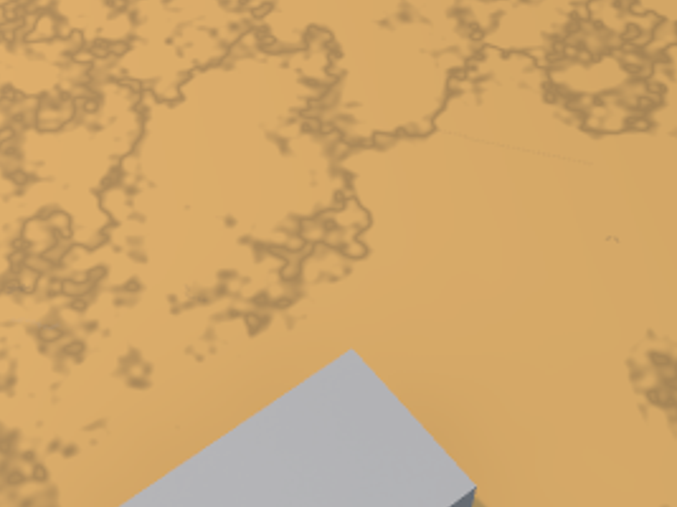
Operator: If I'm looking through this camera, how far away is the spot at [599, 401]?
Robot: Along the camera's viewing axis, the spot at [599, 401] is 21.5 cm out.
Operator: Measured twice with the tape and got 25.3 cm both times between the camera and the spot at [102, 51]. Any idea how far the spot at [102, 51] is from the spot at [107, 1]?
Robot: A straight line from the spot at [102, 51] to the spot at [107, 1] would be 1.3 cm long.
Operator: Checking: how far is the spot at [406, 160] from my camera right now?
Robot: The camera depth at the spot at [406, 160] is 24 cm.
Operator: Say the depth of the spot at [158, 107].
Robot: The depth of the spot at [158, 107] is 24.6 cm.
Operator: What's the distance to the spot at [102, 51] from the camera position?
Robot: Along the camera's viewing axis, the spot at [102, 51] is 25.3 cm out.
